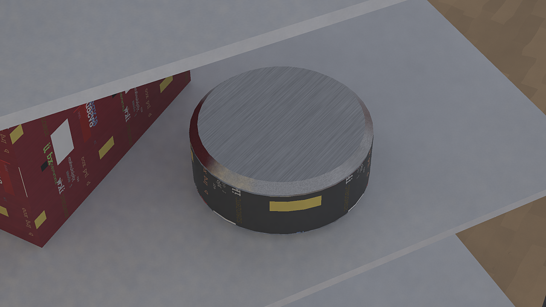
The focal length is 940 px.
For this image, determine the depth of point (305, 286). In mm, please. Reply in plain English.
Along the camera's viewing axis, point (305, 286) is 411 mm out.
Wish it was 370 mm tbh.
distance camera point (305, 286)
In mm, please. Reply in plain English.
Measured from the camera, point (305, 286) is 411 mm away.
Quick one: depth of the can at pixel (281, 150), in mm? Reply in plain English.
The camera is separated from the can at pixel (281, 150) by 420 mm.
